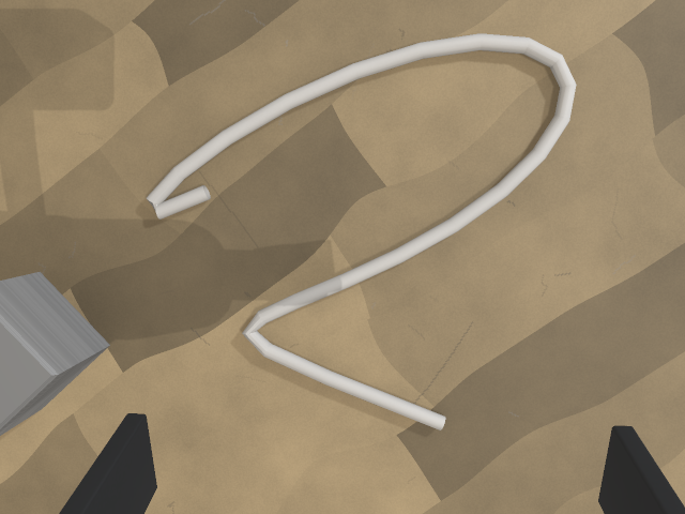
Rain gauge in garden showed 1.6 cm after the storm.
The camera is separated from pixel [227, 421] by 27.1 cm.
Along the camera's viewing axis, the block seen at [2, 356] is 22.4 cm out.
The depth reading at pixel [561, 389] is 26 cm.
